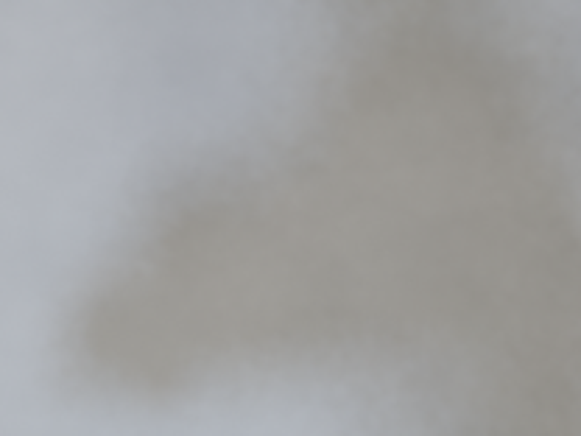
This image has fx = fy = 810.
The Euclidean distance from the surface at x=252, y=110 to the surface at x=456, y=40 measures 0.095m.
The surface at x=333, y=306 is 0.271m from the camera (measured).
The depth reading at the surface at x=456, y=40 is 0.338m.
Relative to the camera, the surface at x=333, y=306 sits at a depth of 0.271m.
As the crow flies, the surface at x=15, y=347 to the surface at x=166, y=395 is 0.047m.
